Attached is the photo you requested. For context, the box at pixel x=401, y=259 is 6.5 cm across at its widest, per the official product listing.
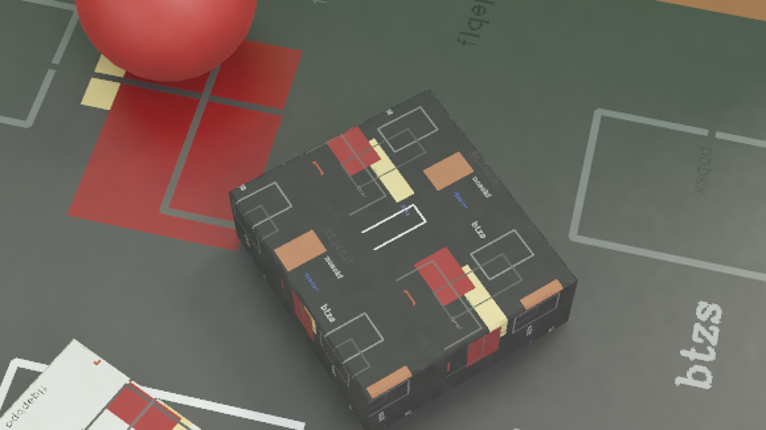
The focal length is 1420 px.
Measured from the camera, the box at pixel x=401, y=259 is 35.7 cm away.
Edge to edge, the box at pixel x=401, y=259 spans 6.5 cm.
